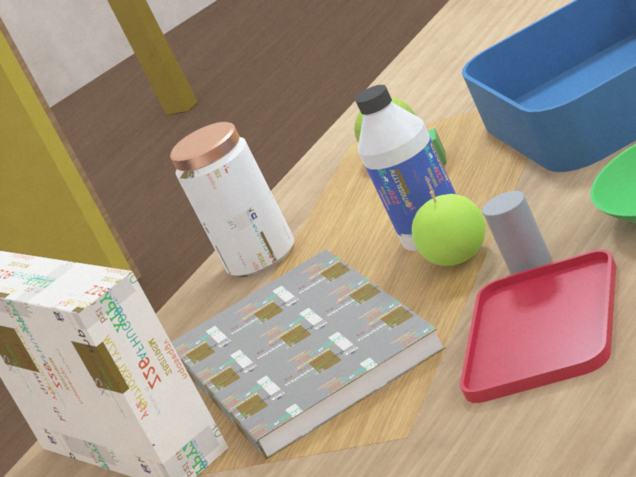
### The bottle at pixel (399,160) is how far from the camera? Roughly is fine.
1.6 m

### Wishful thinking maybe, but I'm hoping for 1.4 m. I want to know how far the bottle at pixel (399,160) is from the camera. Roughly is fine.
1.6 m

